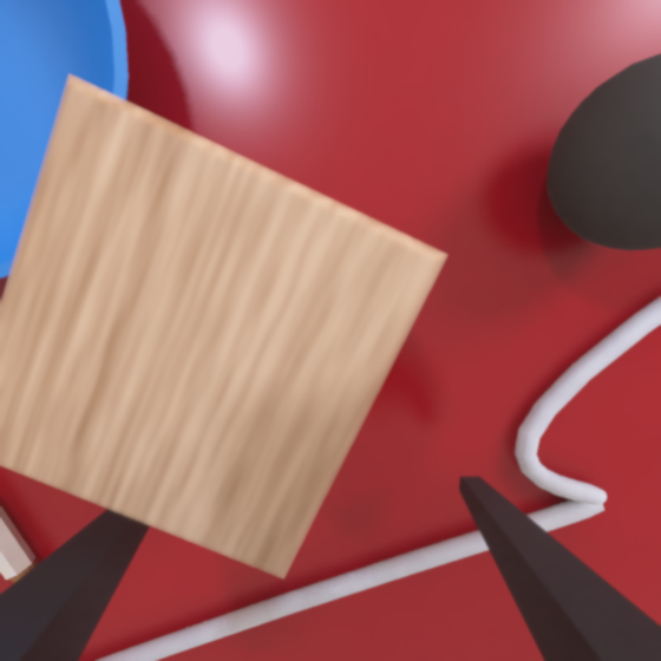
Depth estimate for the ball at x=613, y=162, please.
Measured from the camera, the ball at x=613, y=162 is 76 millimetres away.

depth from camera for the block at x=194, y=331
The z-distance from the camera to the block at x=194, y=331 is 45 millimetres.

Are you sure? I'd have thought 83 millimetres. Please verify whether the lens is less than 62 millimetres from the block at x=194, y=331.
yes

